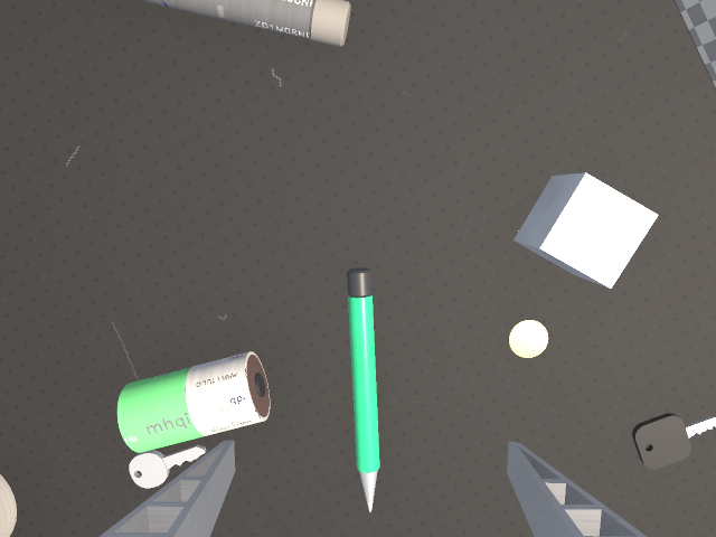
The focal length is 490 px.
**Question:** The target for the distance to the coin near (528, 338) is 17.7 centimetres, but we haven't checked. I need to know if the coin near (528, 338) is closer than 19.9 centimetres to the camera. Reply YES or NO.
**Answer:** NO

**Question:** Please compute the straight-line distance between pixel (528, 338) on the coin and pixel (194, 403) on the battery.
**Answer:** Around 16.1 centimetres.

